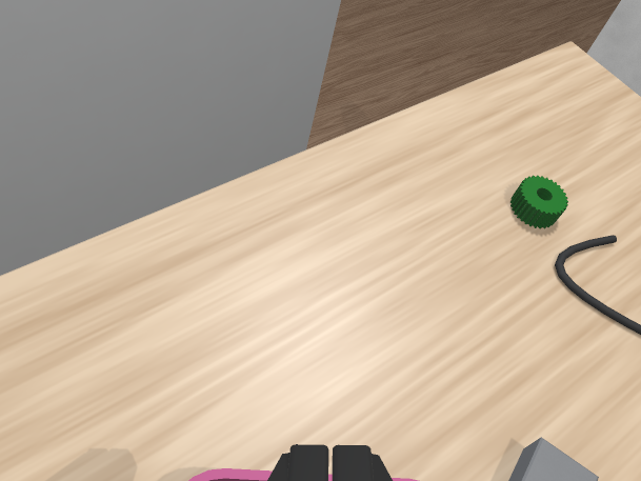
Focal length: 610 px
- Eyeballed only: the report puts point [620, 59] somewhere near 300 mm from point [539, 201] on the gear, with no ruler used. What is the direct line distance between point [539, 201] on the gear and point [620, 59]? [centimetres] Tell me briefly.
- About 27 cm, straight-line.
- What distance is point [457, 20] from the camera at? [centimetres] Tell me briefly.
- Roughly 177.6 cm from the viewpoint.
